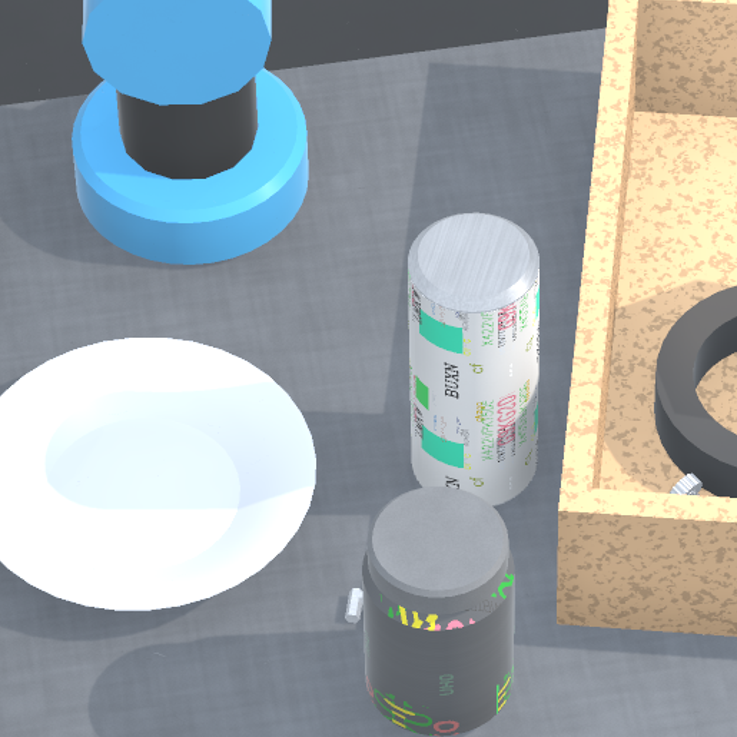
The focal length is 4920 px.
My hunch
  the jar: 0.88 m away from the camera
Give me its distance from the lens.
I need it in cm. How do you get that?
True size ≈ 5.9 cm
Endpoints: (364, 611), (513, 611)
Apparent size = 513 - 364 = 149 px
Depth = focal length · true size / apparent size = 4920 · 5.9 / 149 = 194.8 cm
